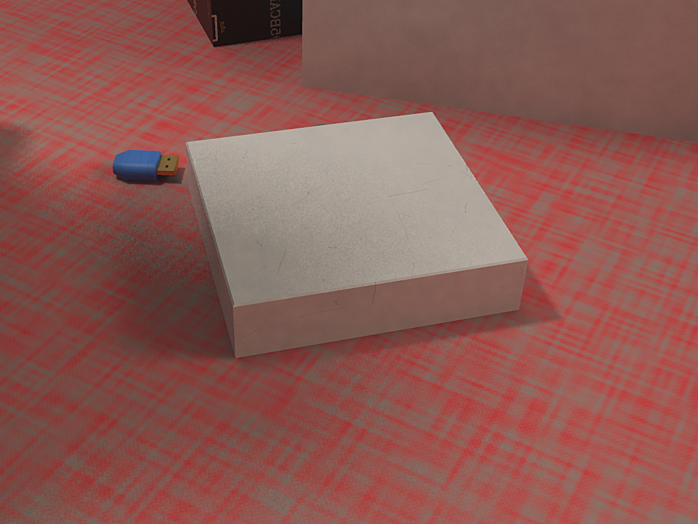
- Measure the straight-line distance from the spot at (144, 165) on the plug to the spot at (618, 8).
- 9.8 inches
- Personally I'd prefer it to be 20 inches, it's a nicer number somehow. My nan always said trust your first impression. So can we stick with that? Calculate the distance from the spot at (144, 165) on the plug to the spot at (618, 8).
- 9.8 inches
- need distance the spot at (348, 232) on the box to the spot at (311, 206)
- 1 inch
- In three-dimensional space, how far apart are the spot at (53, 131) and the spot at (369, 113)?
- 6.7 inches
